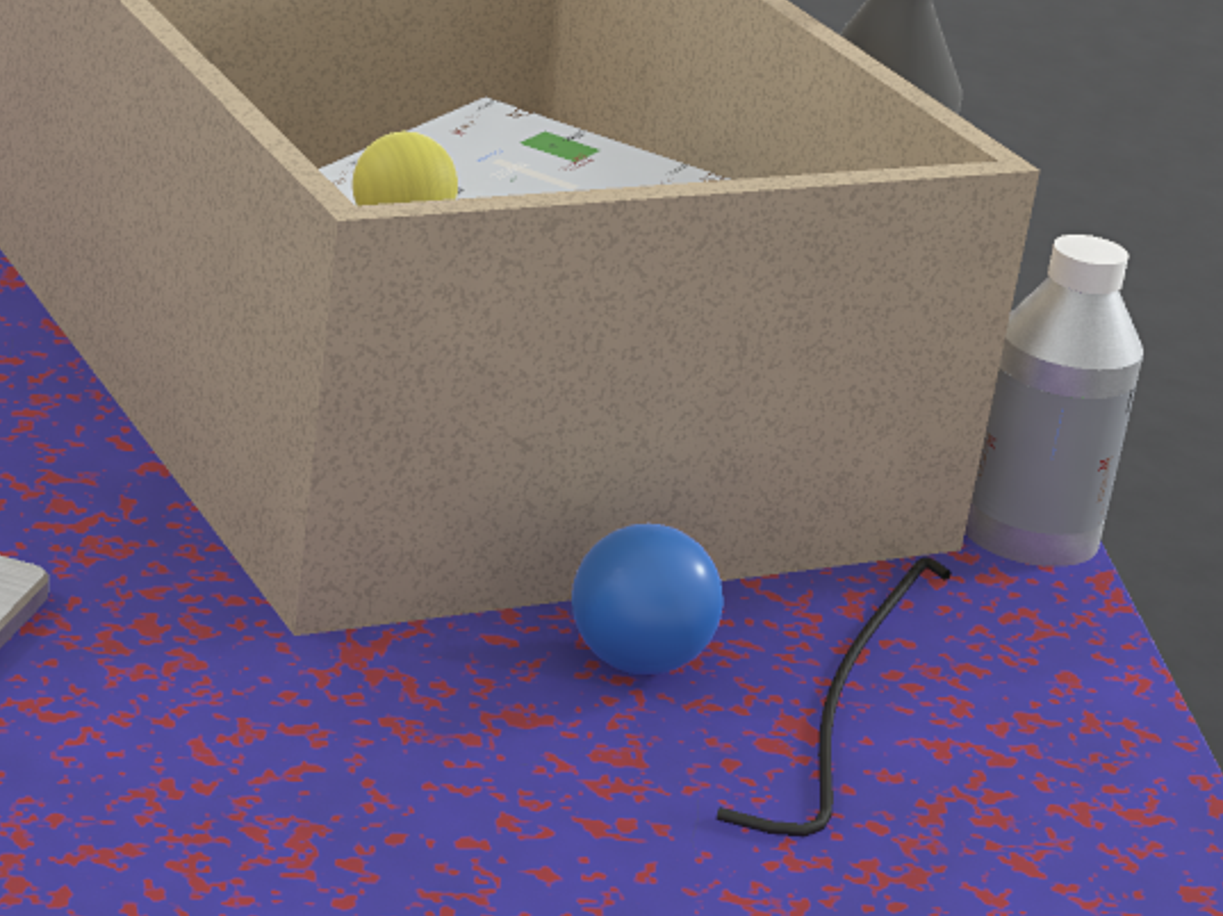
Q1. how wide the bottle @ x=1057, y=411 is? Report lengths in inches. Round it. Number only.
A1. 2

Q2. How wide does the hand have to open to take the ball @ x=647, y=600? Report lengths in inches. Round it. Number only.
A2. 2

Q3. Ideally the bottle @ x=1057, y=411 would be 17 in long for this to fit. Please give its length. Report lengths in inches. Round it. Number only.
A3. 5

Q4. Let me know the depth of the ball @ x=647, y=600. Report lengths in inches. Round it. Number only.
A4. 46

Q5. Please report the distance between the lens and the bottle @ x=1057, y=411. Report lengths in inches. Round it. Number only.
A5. 51

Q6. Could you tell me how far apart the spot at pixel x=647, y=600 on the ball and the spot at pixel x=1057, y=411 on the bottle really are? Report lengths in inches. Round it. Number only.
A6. 9

